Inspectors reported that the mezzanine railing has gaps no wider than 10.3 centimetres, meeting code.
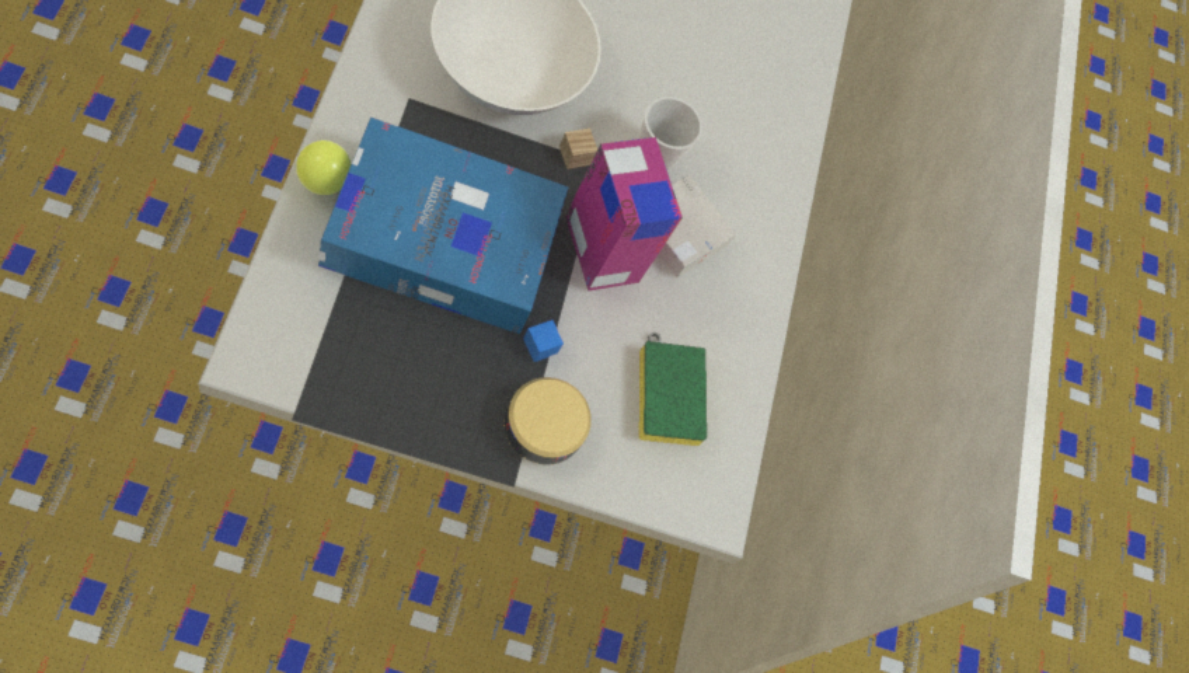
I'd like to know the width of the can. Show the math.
Distance from the camera ~ 121.2 cm
Opposite edges: (510, 402), (584, 439)
Apparent size = sqrt((584 - 510)**2 + (439 - 402)**2) = 83 px
Focal length ~ 1210 px
Real size = distance from the camera * apparent size / focal length = 121.2 * 83 / 1210 = 8.3 cm
